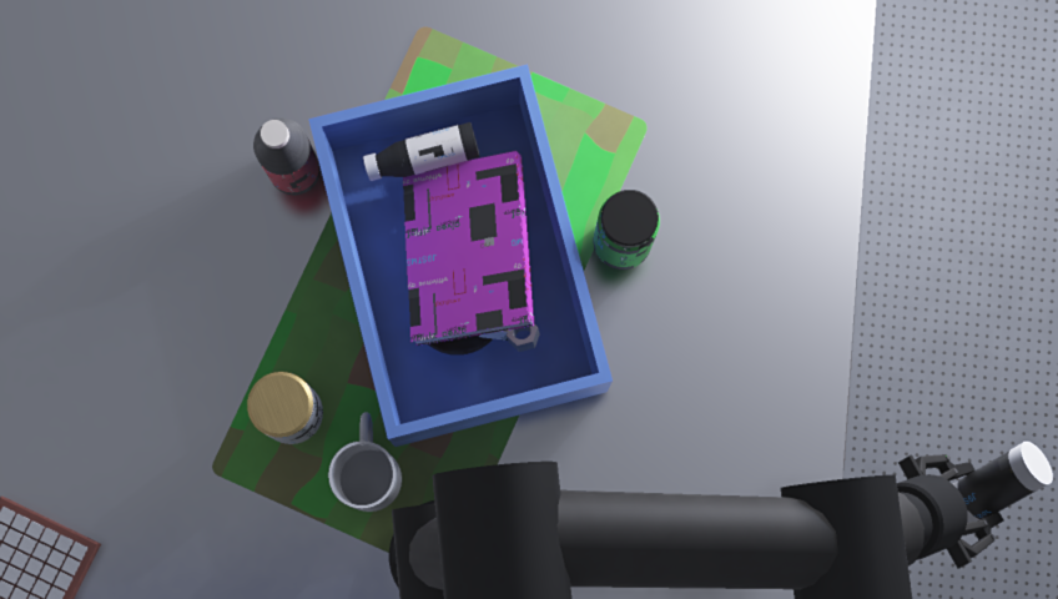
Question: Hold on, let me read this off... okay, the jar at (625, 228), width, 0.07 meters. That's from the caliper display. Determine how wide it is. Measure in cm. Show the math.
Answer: Real size: about 7.0 cm (from the question)
There's nothing to calculate: the width is 7.0 cm.
